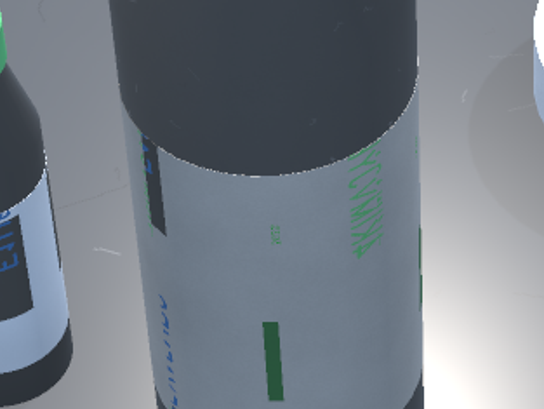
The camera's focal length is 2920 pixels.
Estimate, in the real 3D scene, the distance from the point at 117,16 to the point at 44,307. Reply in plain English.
The straight-line distance between the point at 117,16 and the point at 44,307 is 0.159 m.
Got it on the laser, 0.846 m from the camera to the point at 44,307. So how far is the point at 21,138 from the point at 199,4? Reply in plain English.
The segment joining the point at 21,138 and the point at 199,4 has a length of 0.13 m.
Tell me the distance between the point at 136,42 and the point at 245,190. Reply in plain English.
As the crow flies, the point at 136,42 to the point at 245,190 is 0.047 m.
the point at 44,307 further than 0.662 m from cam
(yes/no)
yes
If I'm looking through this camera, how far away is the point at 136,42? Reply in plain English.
The camera is separated from the point at 136,42 by 0.704 m.
